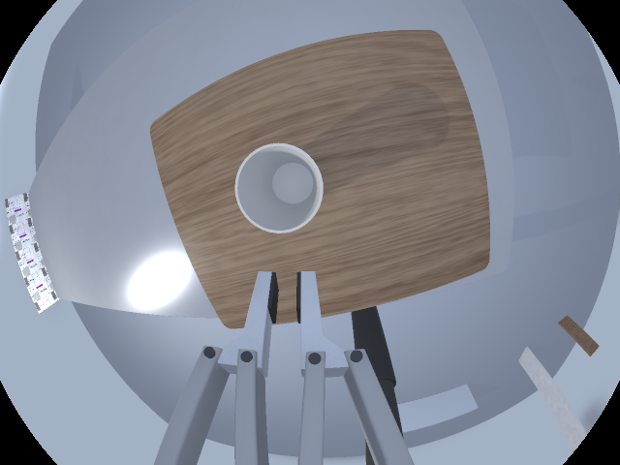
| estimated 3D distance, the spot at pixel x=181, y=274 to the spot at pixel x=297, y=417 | 239 centimetres. |
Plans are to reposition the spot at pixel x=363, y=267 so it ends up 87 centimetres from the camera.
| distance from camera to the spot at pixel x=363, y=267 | 32 centimetres. |
